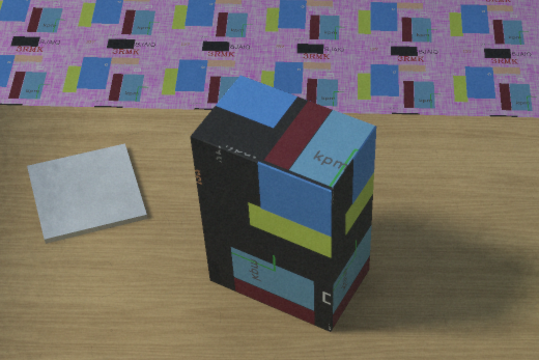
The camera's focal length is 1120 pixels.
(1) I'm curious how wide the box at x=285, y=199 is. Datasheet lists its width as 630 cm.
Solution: About 14 cm, going by the photo. Is 630 cm a typo?
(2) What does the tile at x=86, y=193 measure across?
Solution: 8 cm
